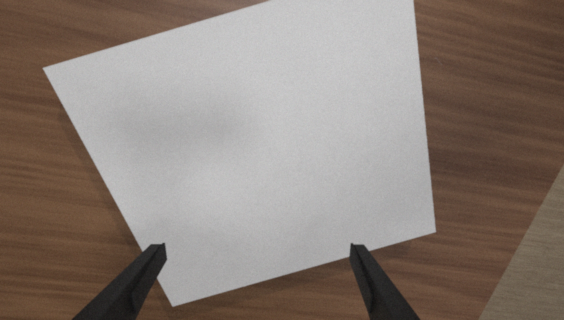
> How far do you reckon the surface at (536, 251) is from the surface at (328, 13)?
140.3 cm
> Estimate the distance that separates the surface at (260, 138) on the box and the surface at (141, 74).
8.3 cm
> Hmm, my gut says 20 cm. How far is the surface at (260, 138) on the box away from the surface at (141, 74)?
8.3 cm
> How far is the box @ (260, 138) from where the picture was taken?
20 cm
